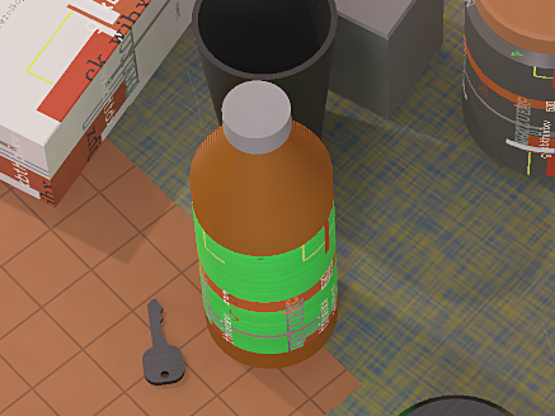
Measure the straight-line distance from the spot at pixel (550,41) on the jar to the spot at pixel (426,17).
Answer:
0.11 m
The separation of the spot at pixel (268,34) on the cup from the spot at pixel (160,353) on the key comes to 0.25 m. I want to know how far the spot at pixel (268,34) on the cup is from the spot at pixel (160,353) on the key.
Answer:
0.25 m
